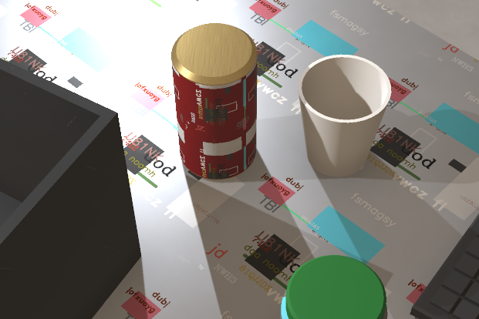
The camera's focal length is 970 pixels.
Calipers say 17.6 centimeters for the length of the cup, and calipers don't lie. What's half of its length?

Going by the figure you gave, it's 8.8 centimeters.

